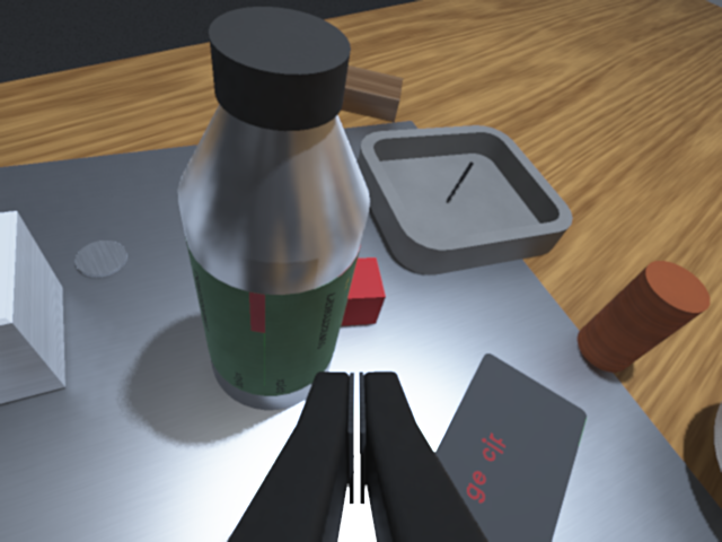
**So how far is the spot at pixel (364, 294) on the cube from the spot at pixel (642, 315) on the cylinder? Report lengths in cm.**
Approximately 12.4 centimeters.

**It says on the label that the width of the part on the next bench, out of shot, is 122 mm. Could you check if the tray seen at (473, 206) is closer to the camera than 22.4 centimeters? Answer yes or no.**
No.

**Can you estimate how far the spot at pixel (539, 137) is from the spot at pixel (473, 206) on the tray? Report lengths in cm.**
Approximately 12.4 centimeters.

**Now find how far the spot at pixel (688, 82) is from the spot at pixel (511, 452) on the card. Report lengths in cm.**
Approximately 50.3 centimeters.

